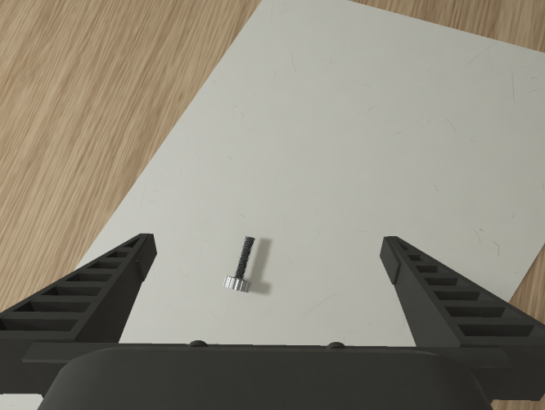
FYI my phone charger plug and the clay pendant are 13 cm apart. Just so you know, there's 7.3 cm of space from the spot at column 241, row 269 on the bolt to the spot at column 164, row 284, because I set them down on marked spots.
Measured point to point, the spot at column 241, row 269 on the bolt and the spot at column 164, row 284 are 7.3 cm apart.
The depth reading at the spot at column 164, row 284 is 26.4 cm.
